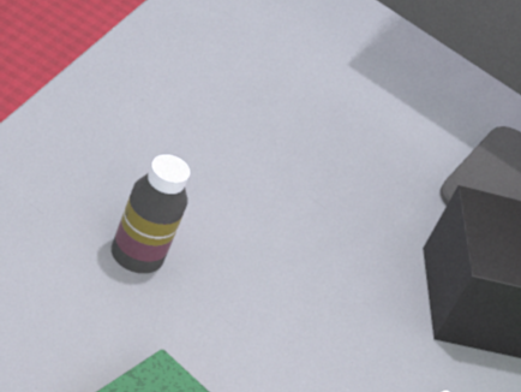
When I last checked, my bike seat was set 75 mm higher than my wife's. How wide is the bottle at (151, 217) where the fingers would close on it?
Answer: I'd say 44 mm.
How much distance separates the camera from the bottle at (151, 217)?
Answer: Close to 1135 mm.
